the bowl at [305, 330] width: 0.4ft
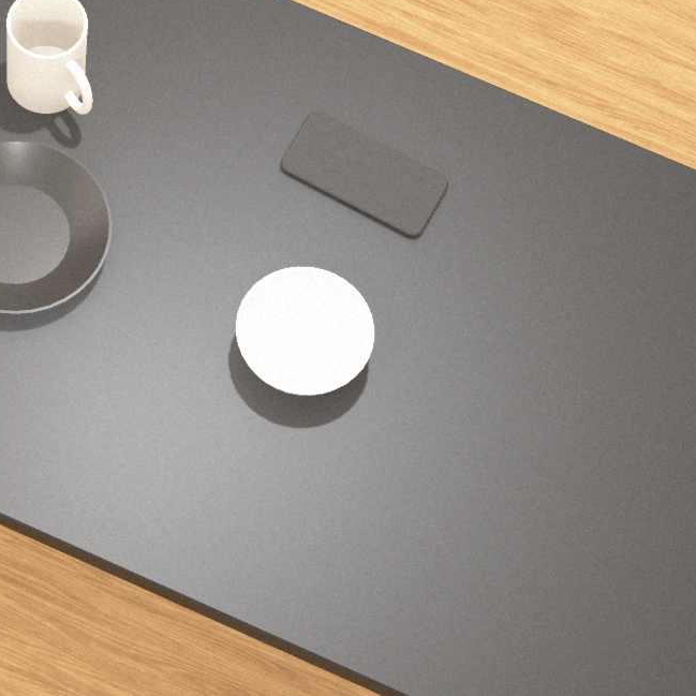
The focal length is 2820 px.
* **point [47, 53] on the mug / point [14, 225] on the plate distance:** 0.6ft
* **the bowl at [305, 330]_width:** 0.4ft
